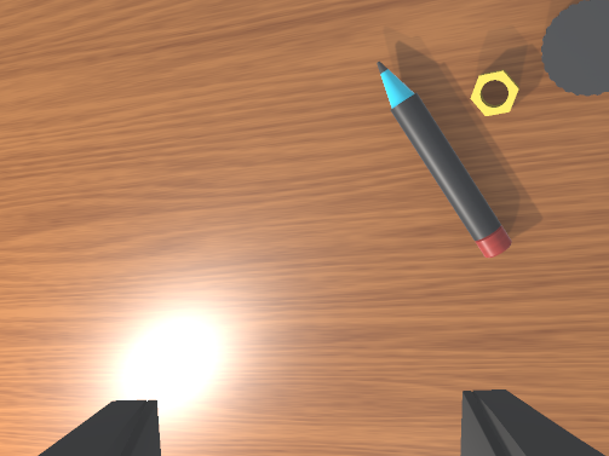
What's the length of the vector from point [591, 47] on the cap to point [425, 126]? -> Measured point to point, point [591, 47] on the cap and point [425, 126] are 80 millimetres apart.
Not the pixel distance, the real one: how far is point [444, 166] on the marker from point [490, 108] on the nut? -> As the crow flies, point [444, 166] on the marker to point [490, 108] on the nut is 34 millimetres.
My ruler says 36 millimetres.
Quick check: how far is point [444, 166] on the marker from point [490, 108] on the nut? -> The Euclidean distance from point [444, 166] on the marker to point [490, 108] on the nut measures 36 millimetres.
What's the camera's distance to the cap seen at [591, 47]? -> Along the camera's viewing axis, the cap seen at [591, 47] is 286 millimetres out.
